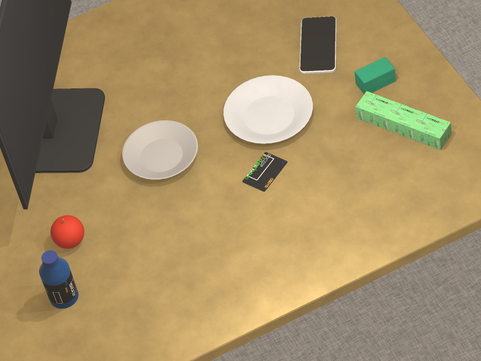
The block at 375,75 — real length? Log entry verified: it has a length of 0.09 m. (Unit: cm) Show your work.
Real span ≈ 9.0 cm (given)
There's nothing to calculate: the length is 9.0 cm.
